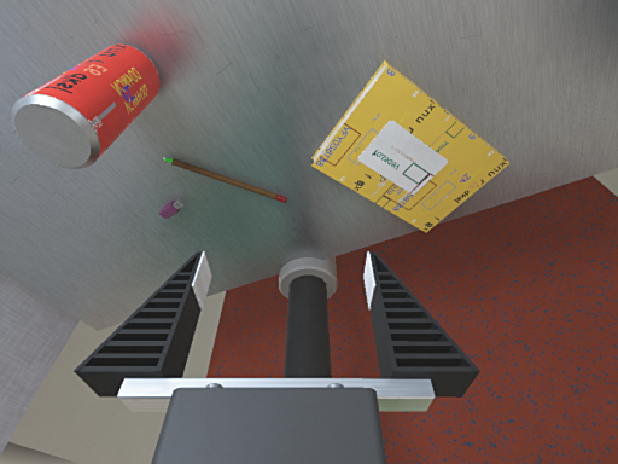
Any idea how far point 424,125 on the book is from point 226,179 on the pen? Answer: 0.226 m
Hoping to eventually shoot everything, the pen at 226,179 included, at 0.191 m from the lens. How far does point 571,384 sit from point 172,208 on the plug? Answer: 0.666 m
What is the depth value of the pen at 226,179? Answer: 0.394 m
